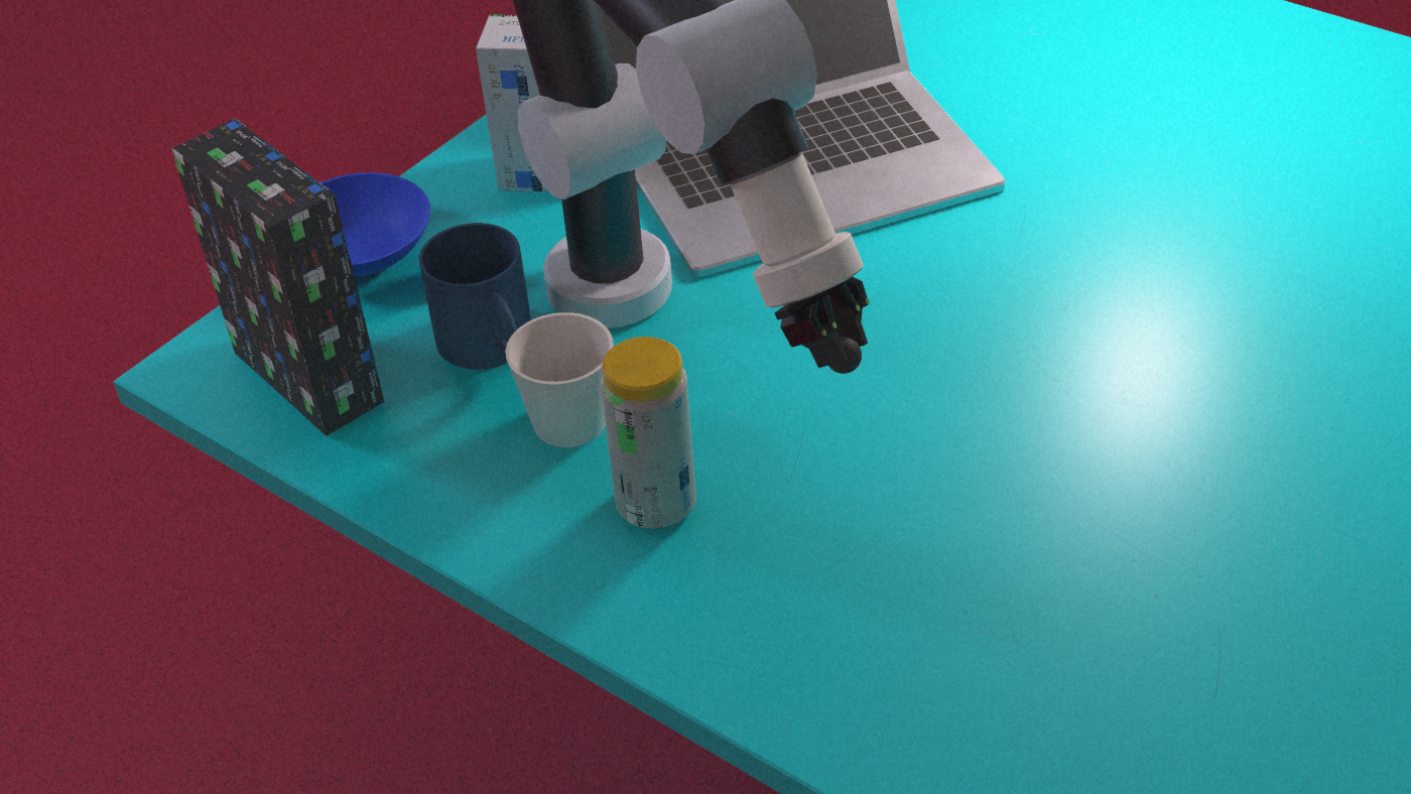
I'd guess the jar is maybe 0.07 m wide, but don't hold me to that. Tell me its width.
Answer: 0.06 m
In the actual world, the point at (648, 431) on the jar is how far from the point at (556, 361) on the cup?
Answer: 0.2 m
